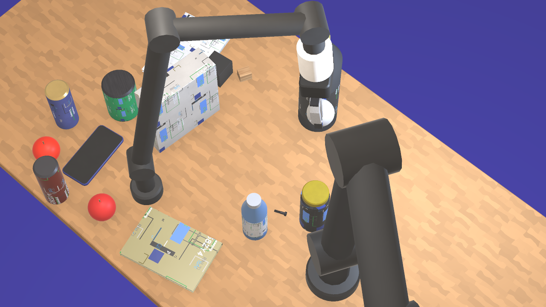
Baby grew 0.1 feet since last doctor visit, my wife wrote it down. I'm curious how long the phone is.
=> 0.5 feet.
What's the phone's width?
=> 0.2 feet.
